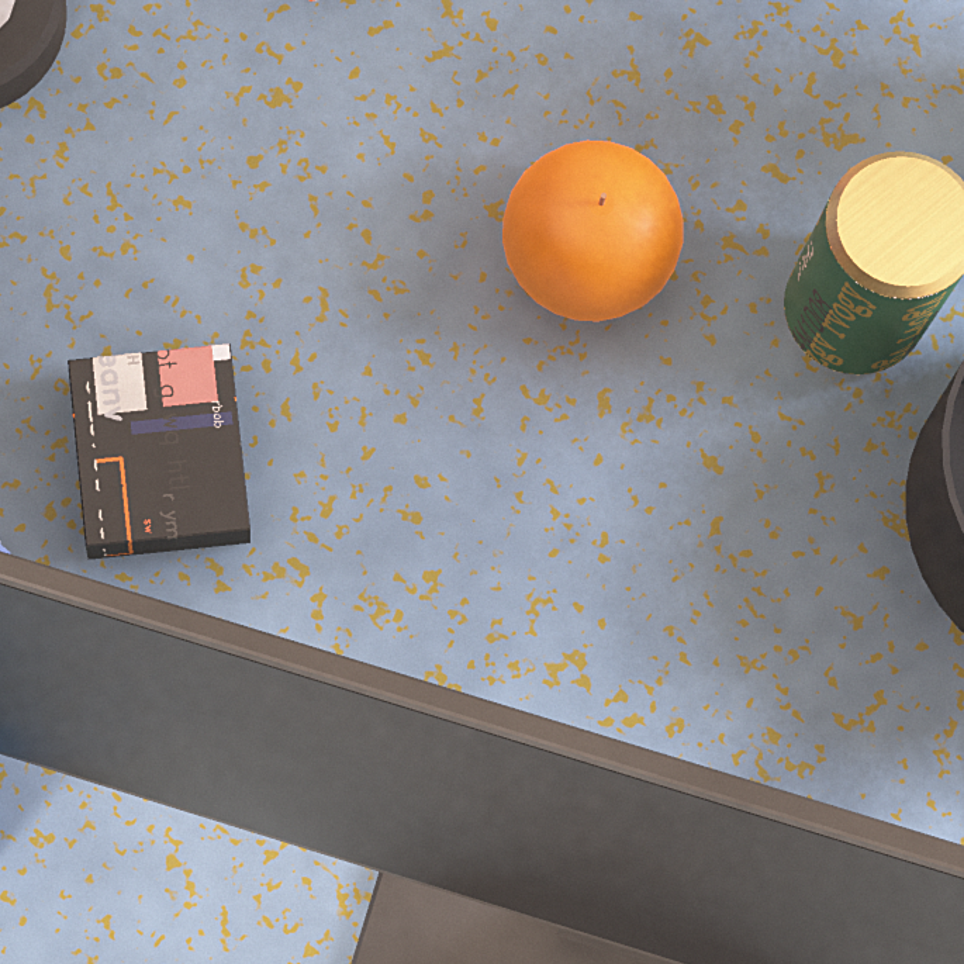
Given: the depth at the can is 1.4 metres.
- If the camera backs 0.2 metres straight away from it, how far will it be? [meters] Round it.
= 1.6
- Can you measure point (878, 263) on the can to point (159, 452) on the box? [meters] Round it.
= 0.3
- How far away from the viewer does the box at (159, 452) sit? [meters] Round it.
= 1.5
